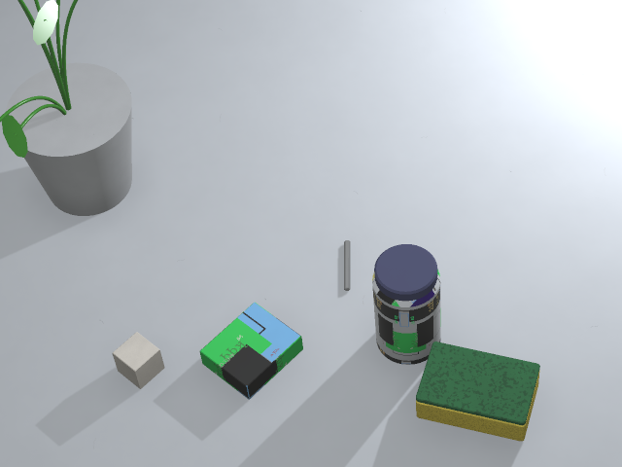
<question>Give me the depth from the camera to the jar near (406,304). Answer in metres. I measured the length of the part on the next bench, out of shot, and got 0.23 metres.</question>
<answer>Roughly 1.5 metres</answer>
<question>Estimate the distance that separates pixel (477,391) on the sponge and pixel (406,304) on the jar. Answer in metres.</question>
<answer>Roughly 0.1 metres</answer>
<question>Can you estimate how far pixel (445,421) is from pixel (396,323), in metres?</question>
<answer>Roughly 0.1 metres</answer>
